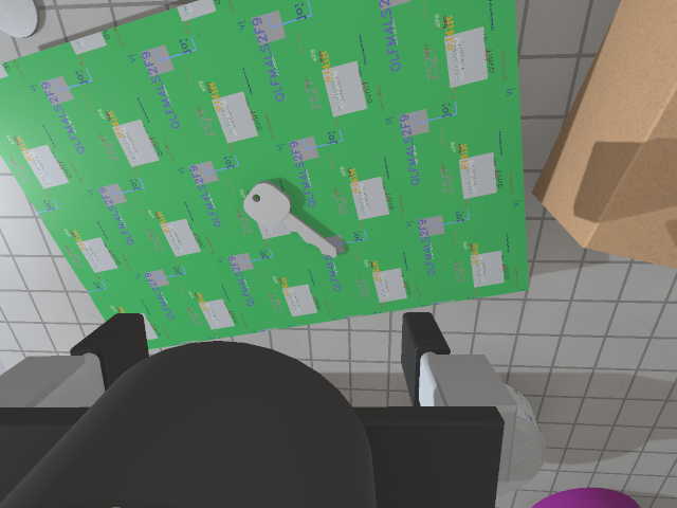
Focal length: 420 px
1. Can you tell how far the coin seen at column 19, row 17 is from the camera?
Estimated at 192 millimetres.
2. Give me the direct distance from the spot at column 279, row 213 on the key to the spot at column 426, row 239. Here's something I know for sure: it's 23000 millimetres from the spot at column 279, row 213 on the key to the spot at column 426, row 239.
23000 millimetres can't be right. It looks like about 75 millimetres.
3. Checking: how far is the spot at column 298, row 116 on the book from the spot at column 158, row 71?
Estimated: 63 millimetres.
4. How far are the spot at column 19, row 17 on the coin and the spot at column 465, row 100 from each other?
~205 millimetres
